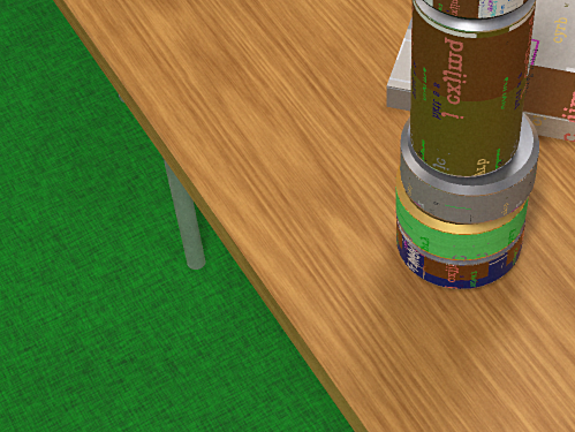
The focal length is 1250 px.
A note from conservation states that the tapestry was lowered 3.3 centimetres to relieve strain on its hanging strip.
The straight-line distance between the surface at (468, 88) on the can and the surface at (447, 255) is 13.9 centimetres.
